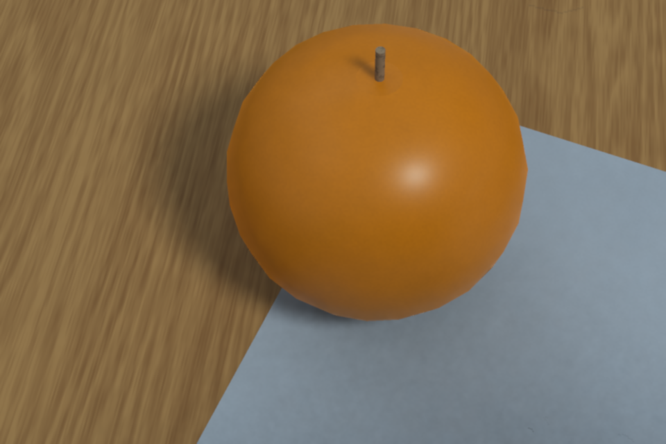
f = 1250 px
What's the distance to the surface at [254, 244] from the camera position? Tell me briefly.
The depth is 33.2 centimeters.
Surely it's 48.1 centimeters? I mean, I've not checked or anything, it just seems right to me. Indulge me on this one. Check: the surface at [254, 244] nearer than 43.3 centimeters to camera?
Yes
